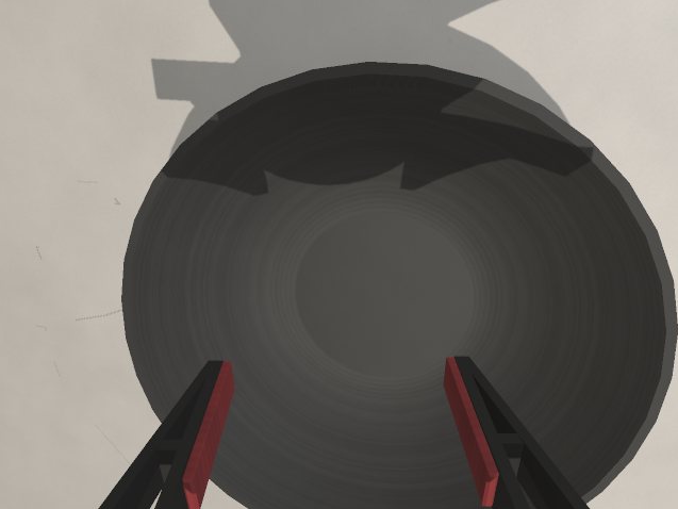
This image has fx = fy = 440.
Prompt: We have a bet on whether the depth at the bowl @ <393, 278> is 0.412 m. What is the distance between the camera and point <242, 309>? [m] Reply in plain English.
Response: The depth is 0.193 m.

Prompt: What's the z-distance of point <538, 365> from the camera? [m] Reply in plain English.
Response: It's roughly 0.172 m from the lens.

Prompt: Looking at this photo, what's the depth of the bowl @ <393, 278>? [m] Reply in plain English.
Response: It's roughly 0.185 m from the lens.

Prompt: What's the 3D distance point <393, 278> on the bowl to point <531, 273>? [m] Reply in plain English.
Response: That's roughly 0.053 m.

